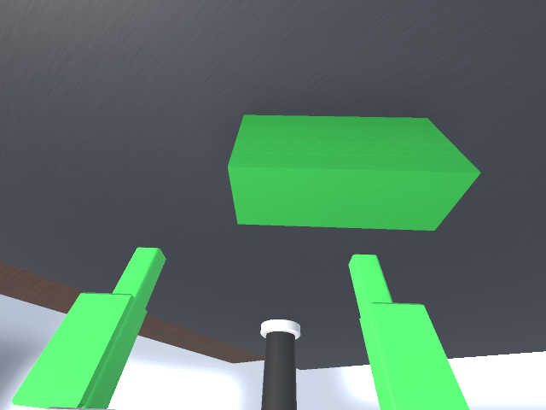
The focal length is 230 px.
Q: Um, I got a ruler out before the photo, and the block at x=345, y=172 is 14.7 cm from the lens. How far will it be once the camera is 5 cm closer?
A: 9.7 cm
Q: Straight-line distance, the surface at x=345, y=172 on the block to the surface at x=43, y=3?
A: 23.4 cm
